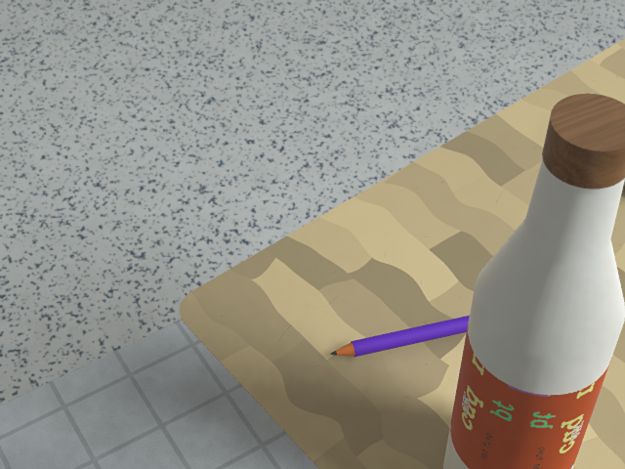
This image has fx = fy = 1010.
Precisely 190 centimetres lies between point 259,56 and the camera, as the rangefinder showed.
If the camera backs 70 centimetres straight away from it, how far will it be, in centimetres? 260 centimetres.
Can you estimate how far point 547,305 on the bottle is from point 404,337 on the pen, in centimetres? 17.3 centimetres.
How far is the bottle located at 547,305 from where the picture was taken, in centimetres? 34.9 centimetres.
